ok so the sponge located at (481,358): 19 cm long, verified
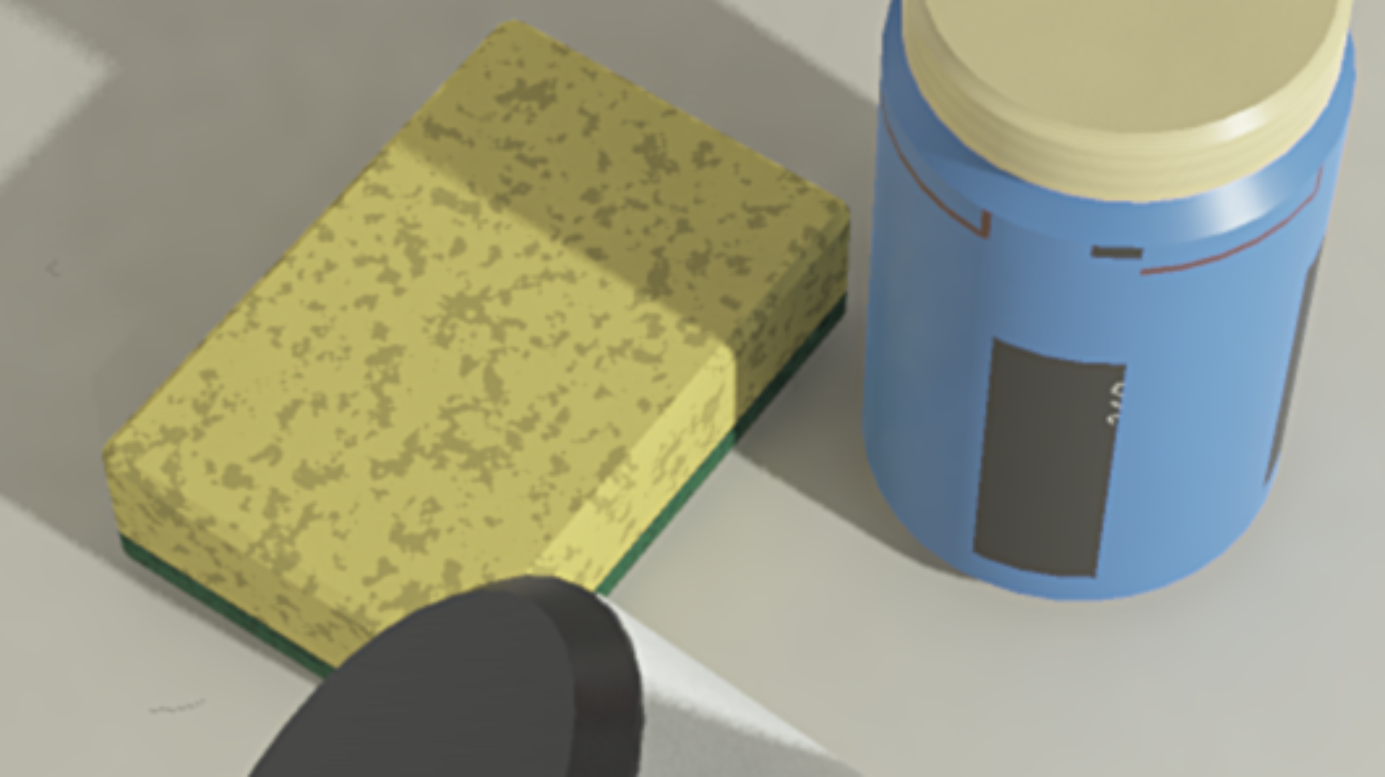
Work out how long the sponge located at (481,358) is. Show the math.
True size: about 19.0 cm (given)
There's nothing to calculate: the length is 19.0 cm.
